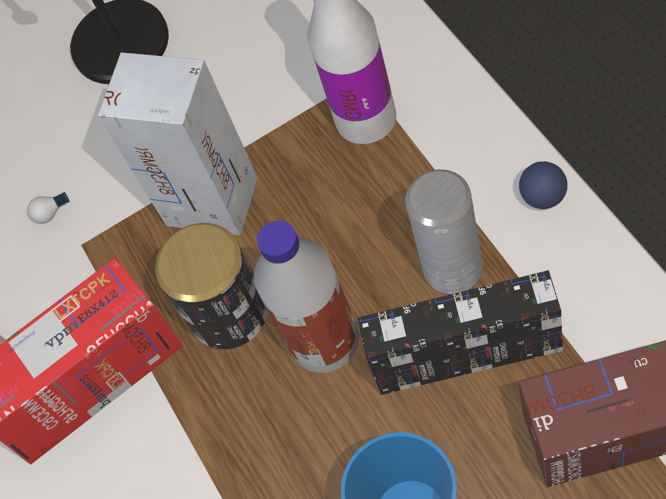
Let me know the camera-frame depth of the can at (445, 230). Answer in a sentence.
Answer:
It's about 99.1 cm away.
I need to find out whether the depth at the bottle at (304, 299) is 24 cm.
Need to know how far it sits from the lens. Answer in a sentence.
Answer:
The camera is 96.4 cm from the bottle at (304, 299).
